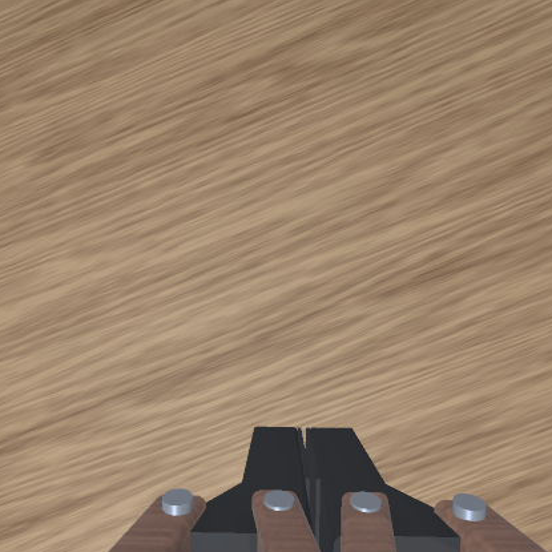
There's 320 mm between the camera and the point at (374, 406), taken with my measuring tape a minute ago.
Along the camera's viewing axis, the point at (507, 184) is 326 mm out.
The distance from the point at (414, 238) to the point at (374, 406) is 98 mm.
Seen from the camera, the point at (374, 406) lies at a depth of 320 mm.
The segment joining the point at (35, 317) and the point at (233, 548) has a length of 286 mm.
